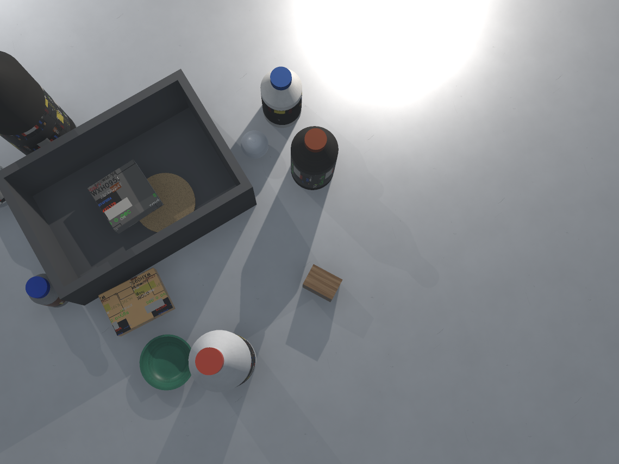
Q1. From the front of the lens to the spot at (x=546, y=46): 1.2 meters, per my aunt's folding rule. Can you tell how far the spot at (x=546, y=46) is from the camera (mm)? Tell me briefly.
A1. 1200 millimeters from the camera.

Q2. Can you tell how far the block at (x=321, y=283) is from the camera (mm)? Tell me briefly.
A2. Depth: 1079 millimeters.

